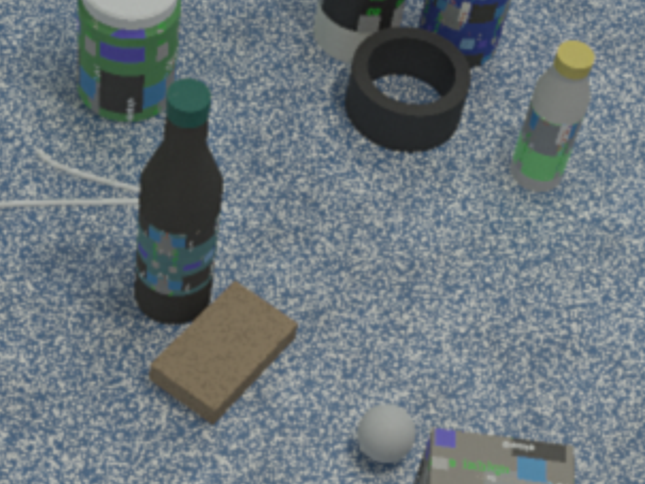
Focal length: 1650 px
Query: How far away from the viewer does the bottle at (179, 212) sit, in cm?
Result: 116 cm.
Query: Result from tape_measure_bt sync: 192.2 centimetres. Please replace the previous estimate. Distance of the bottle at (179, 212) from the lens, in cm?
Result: 192.2 cm.
